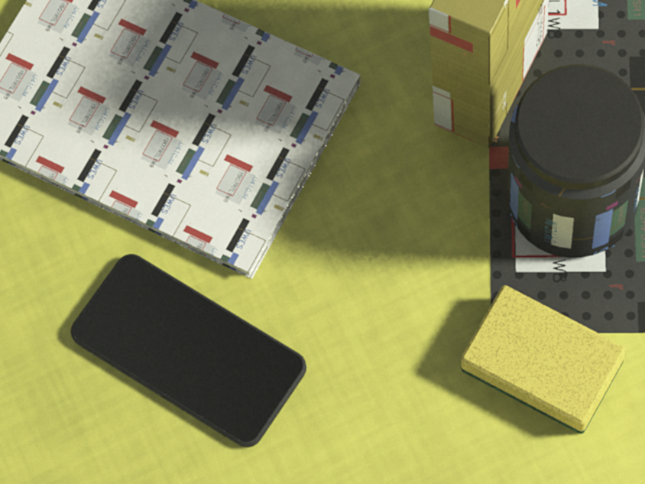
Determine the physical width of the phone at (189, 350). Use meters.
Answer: 0.07m
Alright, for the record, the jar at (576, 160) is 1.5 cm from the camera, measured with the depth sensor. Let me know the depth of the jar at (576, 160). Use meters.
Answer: Roughly 1.48m. The 1.5 cm figure must have the wrong number or unit.
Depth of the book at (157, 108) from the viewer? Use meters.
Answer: 1.63m
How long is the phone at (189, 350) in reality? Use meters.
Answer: 0.15m
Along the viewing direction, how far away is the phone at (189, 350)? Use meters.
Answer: 1.57m
